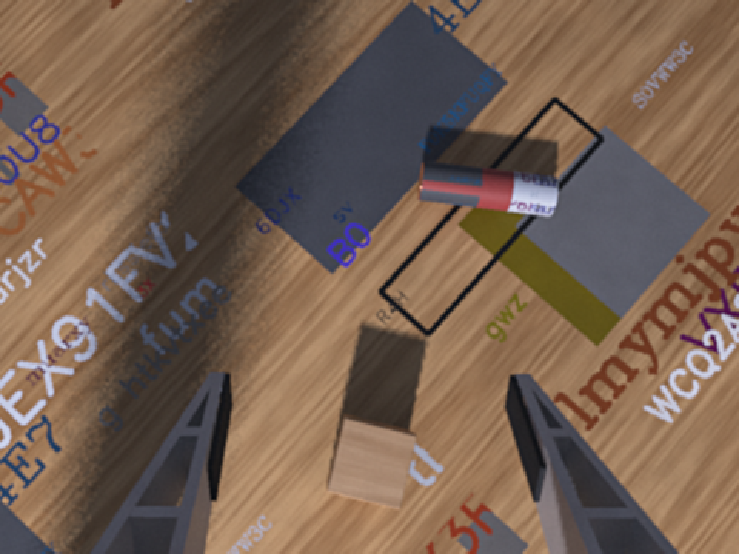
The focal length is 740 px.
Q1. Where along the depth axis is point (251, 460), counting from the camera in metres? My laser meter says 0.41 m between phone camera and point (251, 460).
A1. 0.41 m

